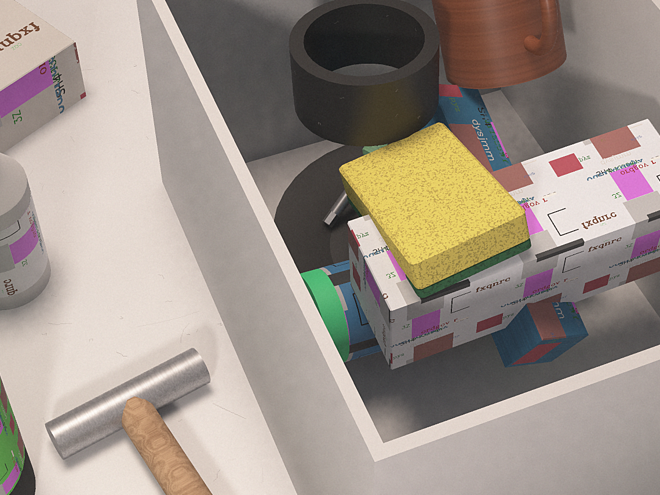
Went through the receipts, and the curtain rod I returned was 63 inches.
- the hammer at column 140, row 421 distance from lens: 32 inches
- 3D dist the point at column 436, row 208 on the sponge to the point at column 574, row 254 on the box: 3 inches
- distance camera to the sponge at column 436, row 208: 29 inches
